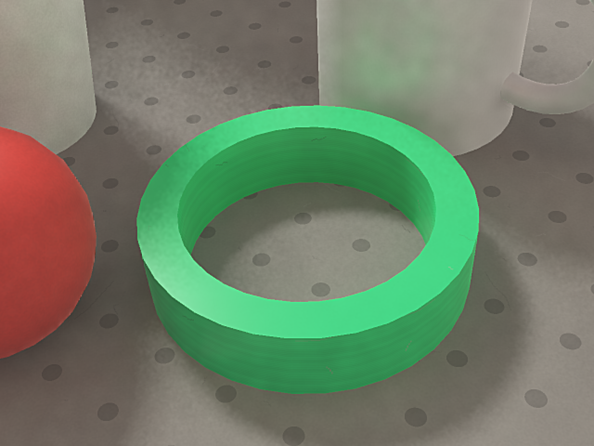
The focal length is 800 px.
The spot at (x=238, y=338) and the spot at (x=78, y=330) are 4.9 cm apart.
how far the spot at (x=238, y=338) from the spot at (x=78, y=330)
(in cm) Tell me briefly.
The answer is 4.9 cm.

